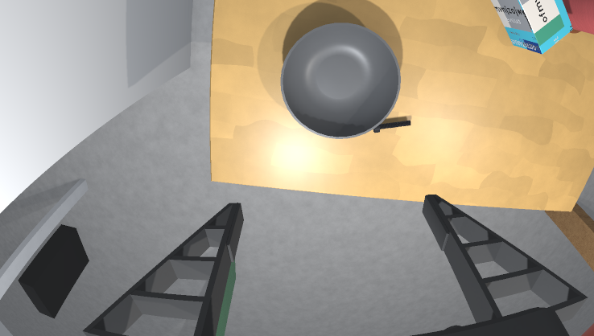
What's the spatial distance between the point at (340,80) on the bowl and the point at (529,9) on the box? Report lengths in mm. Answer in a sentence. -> The 3D distance between the point at (340,80) on the bowl and the point at (529,9) on the box comes to 268 mm.
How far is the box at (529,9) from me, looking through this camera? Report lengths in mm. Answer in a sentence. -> The distance between the lens and the box at (529,9) is 268 mm.
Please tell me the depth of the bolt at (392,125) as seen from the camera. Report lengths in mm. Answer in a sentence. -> The camera is separated from the bolt at (392,125) by 417 mm.
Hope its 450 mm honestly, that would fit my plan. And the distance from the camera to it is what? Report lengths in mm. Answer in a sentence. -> The z-distance from the camera to the bolt at (392,125) is 417 mm.
